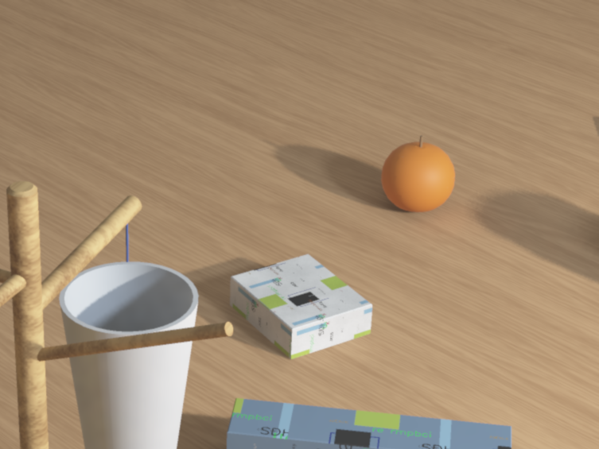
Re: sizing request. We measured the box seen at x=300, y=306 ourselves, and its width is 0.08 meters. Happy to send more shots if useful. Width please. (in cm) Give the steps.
Real span ≈ 8.0 cm (your figure)
So the width is 8.0 cm.
